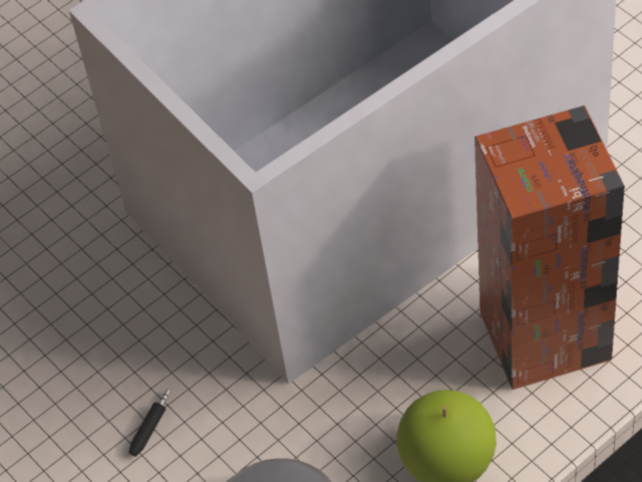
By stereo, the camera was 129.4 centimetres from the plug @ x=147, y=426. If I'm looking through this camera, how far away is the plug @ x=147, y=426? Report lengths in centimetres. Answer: 129.4
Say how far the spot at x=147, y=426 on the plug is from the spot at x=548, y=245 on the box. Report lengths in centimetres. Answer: 31.2
